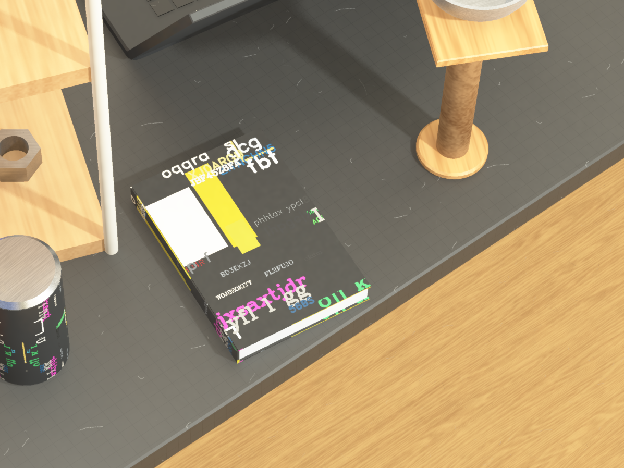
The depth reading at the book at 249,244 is 184 cm.
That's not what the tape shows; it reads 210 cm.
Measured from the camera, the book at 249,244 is 210 cm away.
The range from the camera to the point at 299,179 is 217 cm.
